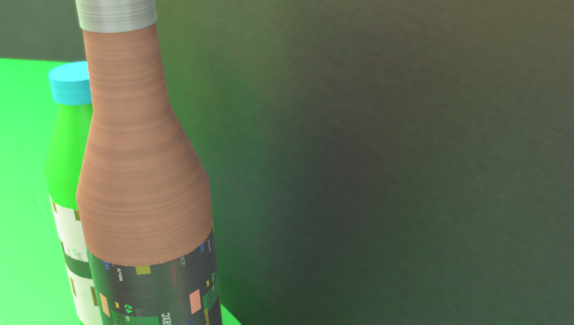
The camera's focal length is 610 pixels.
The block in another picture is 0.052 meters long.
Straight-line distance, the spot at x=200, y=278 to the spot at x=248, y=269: 0.079 meters.
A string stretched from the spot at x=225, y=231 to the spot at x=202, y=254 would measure 0.091 meters.
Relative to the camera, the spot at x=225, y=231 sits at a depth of 0.373 meters.
